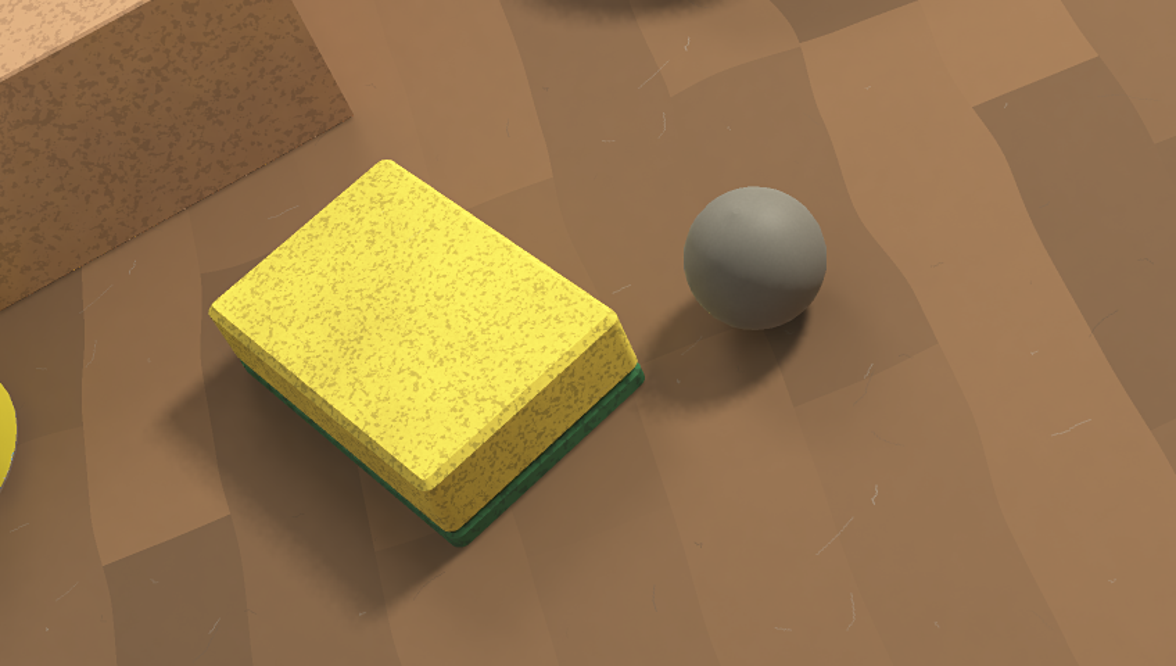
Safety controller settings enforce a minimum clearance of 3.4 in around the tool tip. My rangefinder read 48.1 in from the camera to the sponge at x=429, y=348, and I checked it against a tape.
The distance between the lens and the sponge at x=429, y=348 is 48.1 in.
